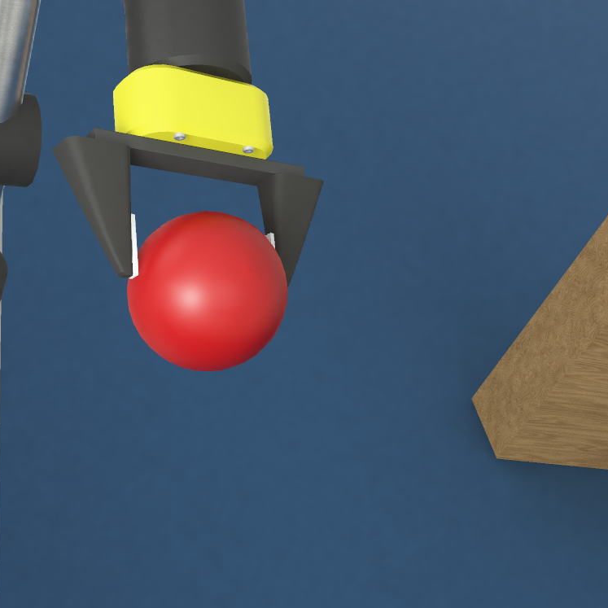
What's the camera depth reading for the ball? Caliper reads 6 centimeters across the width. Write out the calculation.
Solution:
Actual span = 6.0 cm, as given
Opposite edges: (138, 266), (281, 318)
Apparent span = sqrt((281 - 138)^2 + (318 - 266)^2) = 152 px
Focal length ≈ 980 px
Depth = focal length * actual span / apparent span = 980 * 6.0 / 152 = 38.7 cm
